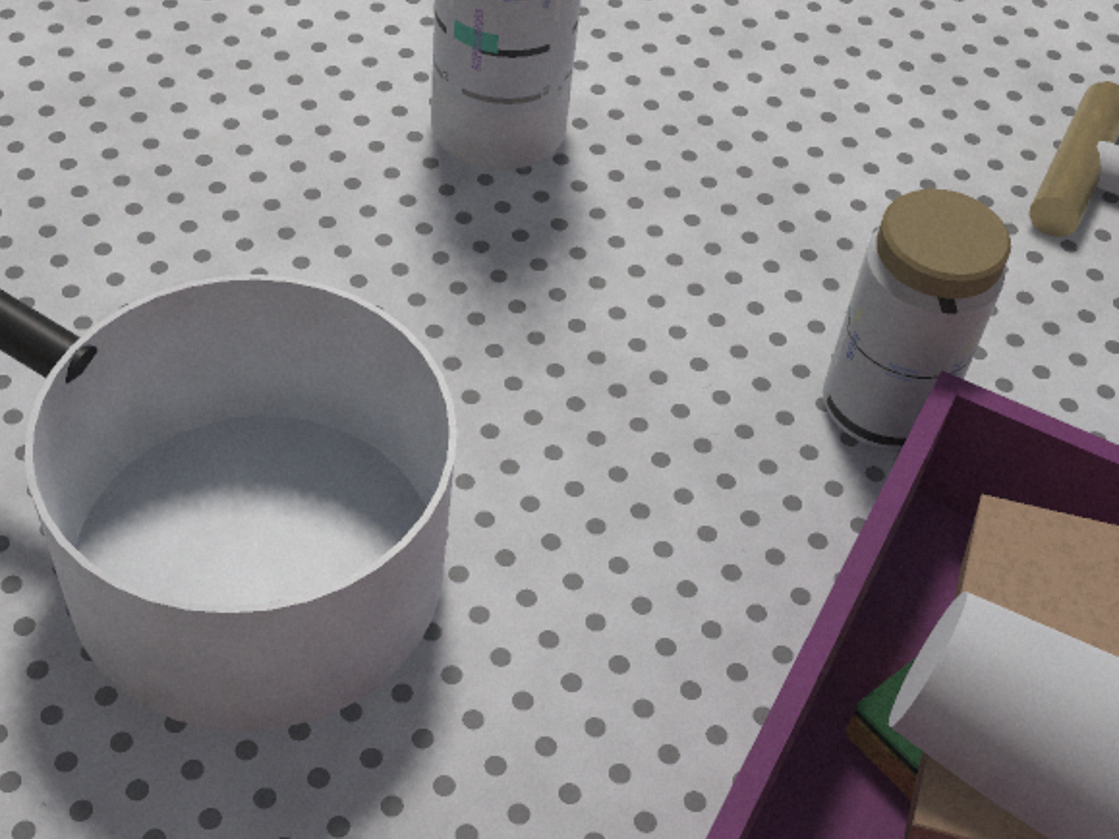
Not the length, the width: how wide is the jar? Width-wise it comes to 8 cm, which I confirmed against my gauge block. 8 cm
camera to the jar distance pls 99 cm
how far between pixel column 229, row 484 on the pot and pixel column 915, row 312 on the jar 43.4 cm
